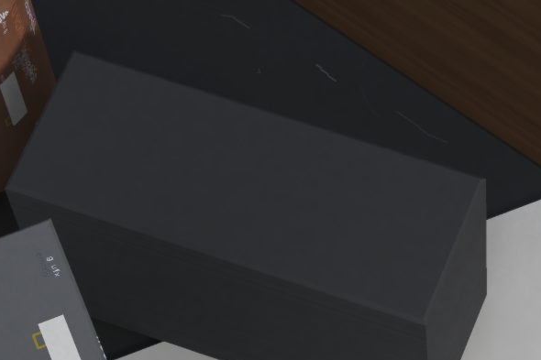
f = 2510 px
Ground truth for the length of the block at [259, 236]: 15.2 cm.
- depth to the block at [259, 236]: 73.2 cm
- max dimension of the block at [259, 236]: 15.2 cm
